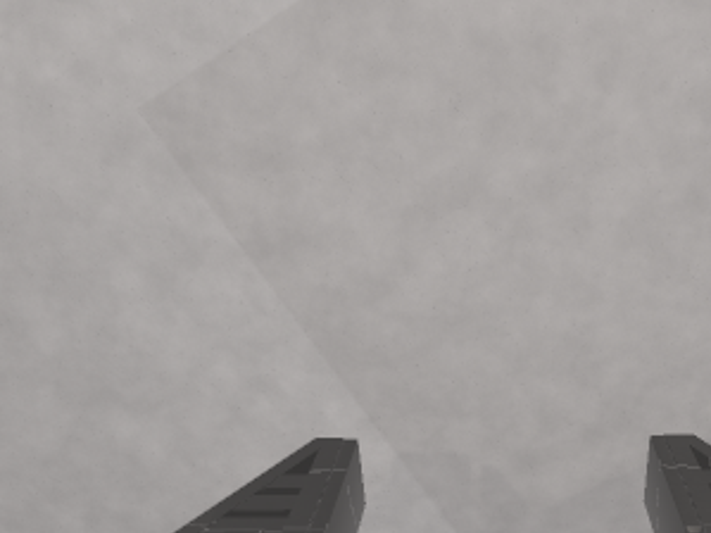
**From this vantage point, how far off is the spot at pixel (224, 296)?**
91.3 centimeters

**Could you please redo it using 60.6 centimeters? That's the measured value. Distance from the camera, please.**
60.6 centimeters

